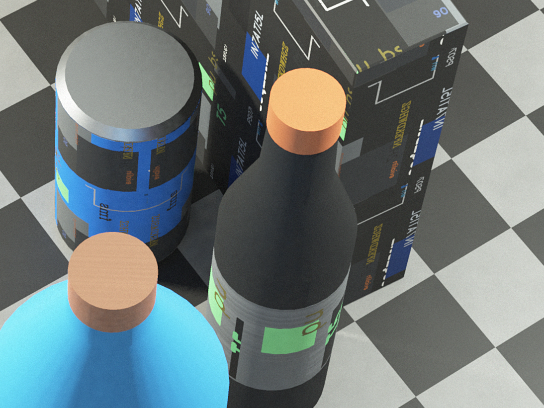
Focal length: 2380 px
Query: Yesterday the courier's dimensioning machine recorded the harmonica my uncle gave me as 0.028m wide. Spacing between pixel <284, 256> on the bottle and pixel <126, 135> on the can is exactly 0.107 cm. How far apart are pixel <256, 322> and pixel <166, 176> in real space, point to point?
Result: 0.096m
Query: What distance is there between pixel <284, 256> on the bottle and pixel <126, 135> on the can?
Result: I think there's been a mix-up: it looks like 0.107m, not 0.107 cm.
